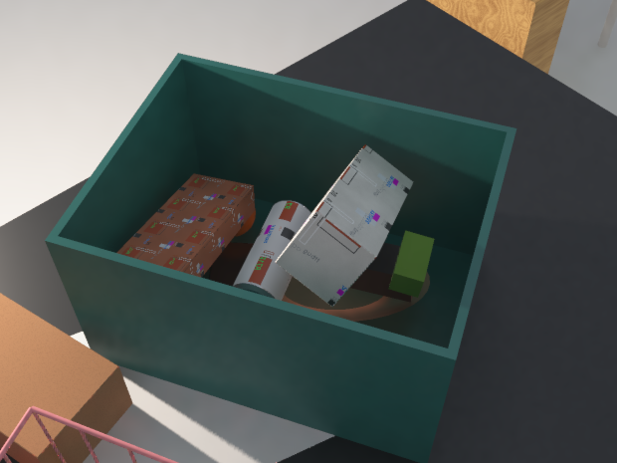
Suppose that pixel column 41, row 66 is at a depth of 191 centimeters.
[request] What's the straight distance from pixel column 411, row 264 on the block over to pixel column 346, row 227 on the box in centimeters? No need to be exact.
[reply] roughly 9 centimeters
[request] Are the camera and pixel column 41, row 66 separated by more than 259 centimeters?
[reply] no
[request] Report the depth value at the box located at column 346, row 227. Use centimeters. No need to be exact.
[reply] roughly 59 centimeters
